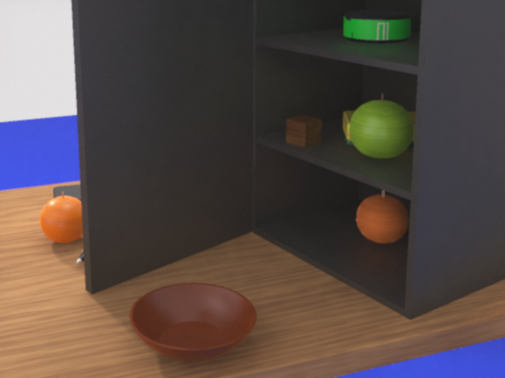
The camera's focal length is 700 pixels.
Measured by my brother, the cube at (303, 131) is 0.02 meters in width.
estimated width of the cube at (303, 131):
0.02 meters
